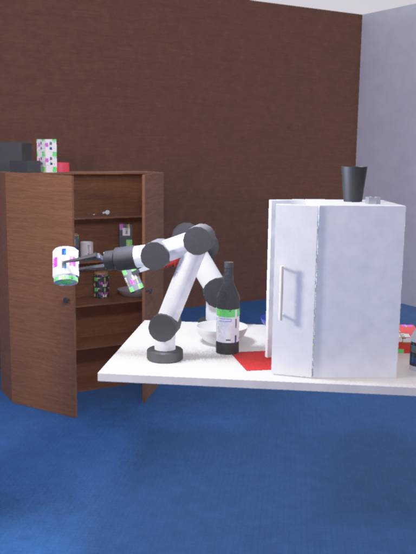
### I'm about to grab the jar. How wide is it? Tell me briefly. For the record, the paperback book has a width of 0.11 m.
0.08 m

